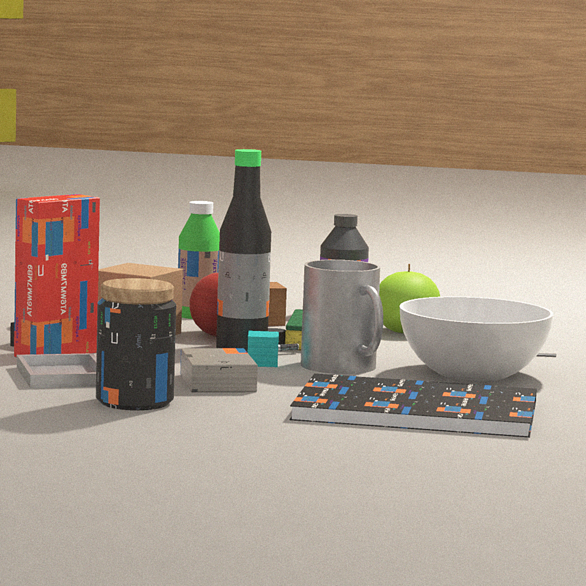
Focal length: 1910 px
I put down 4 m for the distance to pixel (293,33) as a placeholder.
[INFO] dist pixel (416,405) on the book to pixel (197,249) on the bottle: 0.57 m
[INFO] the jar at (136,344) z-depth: 1.87 m
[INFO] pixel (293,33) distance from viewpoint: 4.48 m
